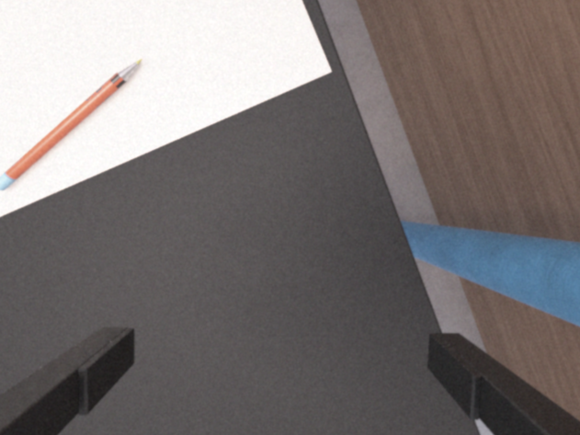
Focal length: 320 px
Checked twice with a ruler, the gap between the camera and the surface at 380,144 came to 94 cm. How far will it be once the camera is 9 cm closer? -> 85 cm
